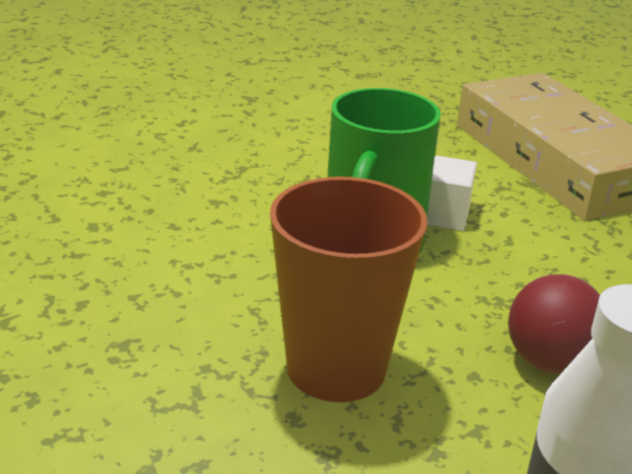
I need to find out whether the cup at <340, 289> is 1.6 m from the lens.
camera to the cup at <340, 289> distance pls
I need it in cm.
44.9 cm

